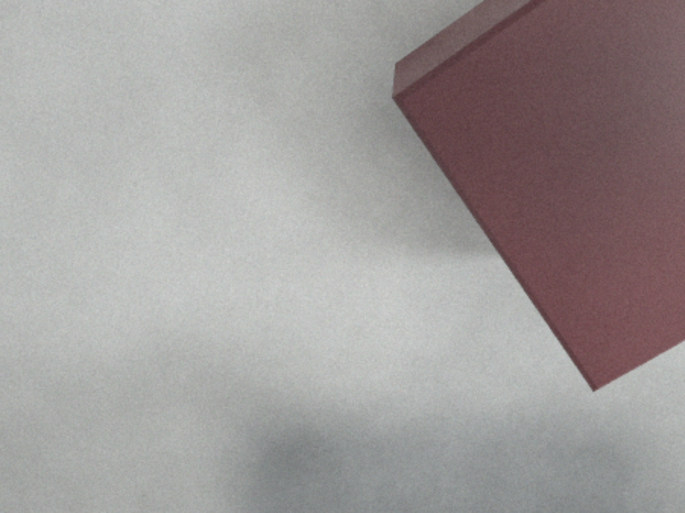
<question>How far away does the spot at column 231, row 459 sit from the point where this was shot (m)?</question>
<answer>0.219 meters</answer>
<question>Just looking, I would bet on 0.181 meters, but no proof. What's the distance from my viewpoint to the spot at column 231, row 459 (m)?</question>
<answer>0.219 meters</answer>
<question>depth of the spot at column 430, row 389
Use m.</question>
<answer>0.204 meters</answer>
